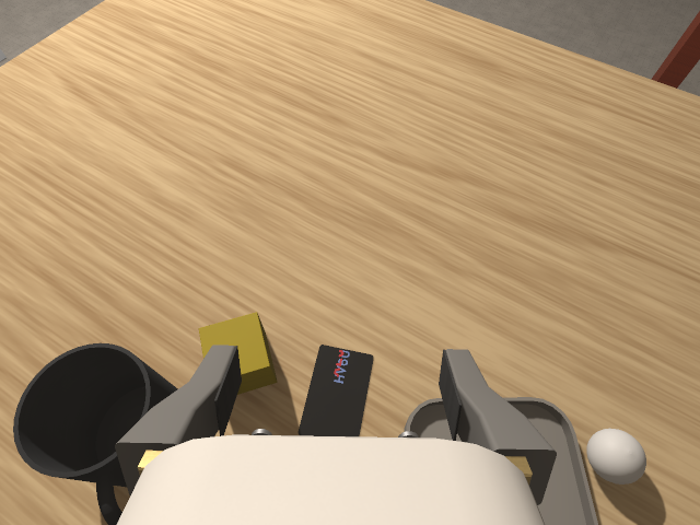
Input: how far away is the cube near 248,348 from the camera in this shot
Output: Around 38 cm
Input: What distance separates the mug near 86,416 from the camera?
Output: Around 37 cm
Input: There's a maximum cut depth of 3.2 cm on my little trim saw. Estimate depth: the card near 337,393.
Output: Around 41 cm
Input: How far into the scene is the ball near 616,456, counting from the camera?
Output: Around 35 cm
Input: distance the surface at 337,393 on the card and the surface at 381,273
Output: Around 13 cm
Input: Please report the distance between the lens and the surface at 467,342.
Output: Around 44 cm
